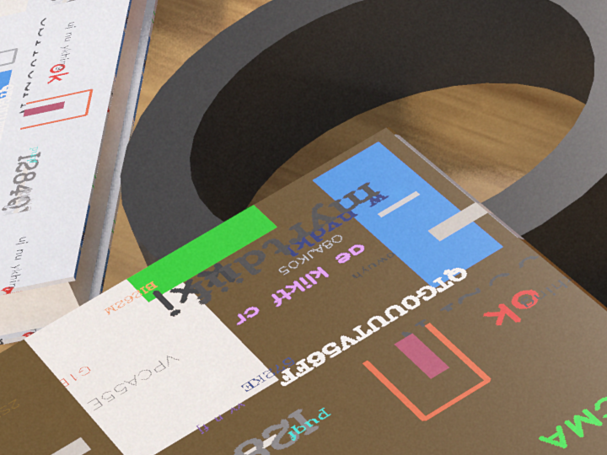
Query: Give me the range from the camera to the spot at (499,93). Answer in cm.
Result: 61.2
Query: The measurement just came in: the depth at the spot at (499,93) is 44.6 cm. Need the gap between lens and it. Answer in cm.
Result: 44.6
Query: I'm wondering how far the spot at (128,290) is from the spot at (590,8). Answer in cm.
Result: 9.2
